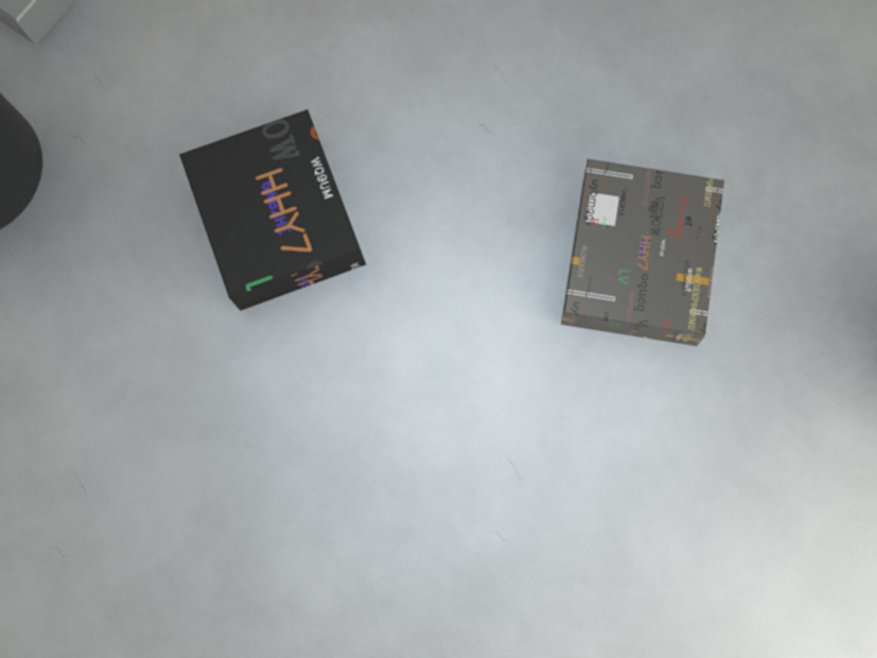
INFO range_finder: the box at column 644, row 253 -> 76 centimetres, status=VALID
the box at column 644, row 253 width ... 9.5 centimetres.
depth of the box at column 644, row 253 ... 76 centimetres.
